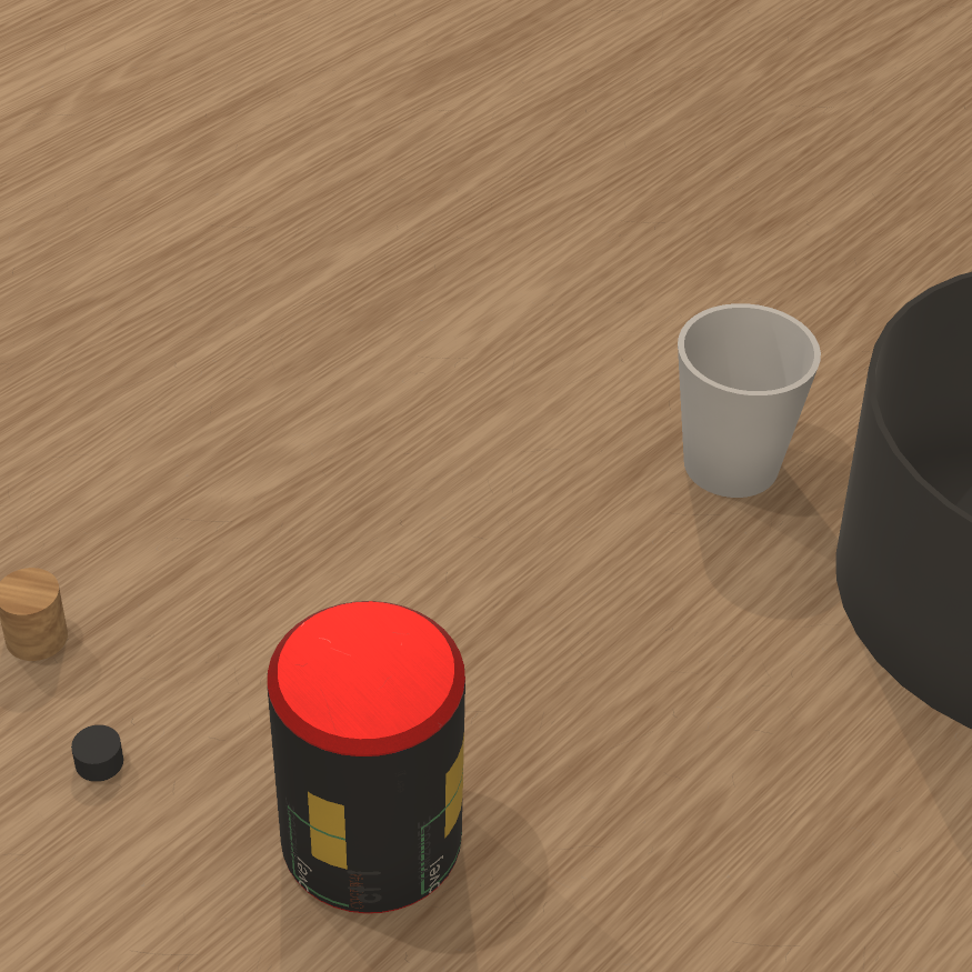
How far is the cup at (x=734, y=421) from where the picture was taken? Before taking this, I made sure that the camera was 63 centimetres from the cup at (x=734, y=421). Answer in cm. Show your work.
Distance from the camera ≈ 63.0 cm (your figure)
Answer: 63.0 cm
